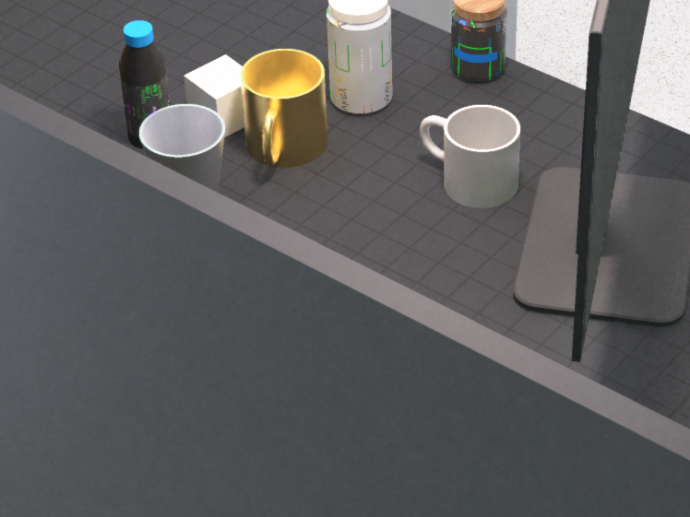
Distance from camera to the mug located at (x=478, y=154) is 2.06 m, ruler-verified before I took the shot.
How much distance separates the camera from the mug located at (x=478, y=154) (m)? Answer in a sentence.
In camera coordinates, the mug located at (x=478, y=154) has a depth of 2.06 m.

